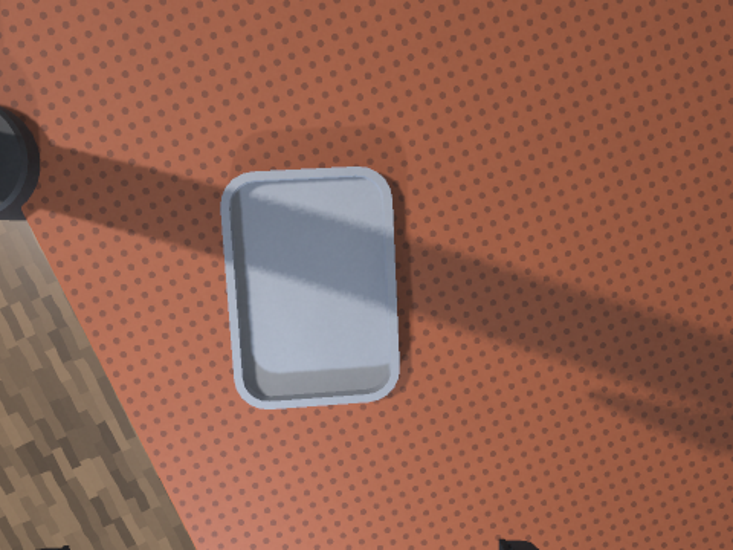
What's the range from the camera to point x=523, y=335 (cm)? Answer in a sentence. I'd say 42.1 centimetres.
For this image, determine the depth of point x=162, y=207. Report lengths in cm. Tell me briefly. Roughly 37.5 centimetres from the viewpoint.
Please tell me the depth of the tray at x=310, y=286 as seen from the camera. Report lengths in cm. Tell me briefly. Looks like 39.2 centimetres.
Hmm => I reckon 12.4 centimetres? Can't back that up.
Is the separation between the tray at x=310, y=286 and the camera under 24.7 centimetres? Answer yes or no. No.
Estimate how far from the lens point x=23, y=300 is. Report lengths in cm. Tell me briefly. About 97.1 centimetres from the camera.
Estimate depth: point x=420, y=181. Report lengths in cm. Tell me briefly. Roughly 39.7 centimetres.
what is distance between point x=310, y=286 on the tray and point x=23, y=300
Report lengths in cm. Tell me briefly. Looks like 88.6 centimetres.
